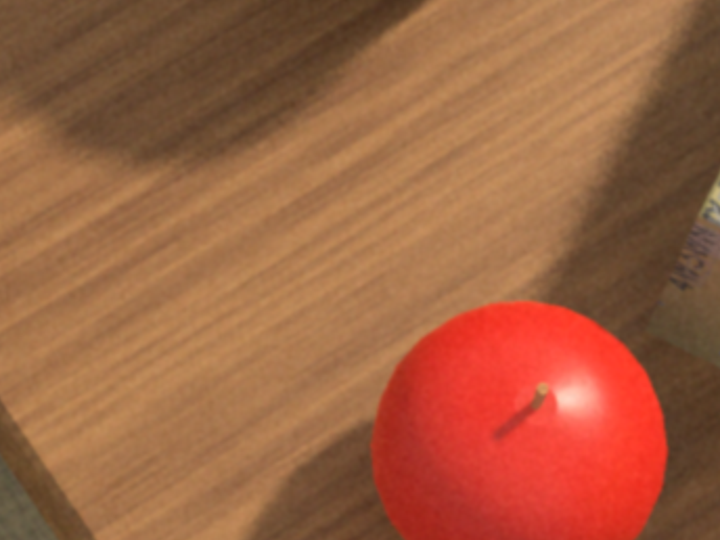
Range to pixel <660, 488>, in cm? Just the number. 87.5
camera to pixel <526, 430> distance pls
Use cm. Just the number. 85
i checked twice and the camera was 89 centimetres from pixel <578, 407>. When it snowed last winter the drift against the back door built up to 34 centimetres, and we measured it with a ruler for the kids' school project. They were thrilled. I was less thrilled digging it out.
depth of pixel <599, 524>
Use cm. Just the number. 89.3
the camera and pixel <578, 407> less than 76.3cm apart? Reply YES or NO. NO
